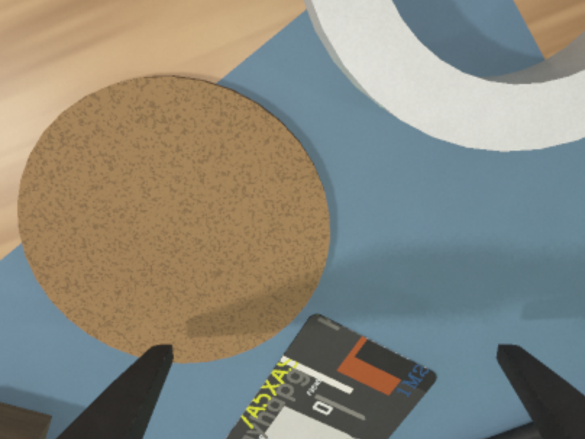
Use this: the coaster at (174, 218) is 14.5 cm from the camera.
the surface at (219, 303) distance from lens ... 15.6 cm.
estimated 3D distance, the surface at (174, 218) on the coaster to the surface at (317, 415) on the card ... 9.1 cm.
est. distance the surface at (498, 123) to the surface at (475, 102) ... 0.8 cm.
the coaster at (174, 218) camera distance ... 14.5 cm.
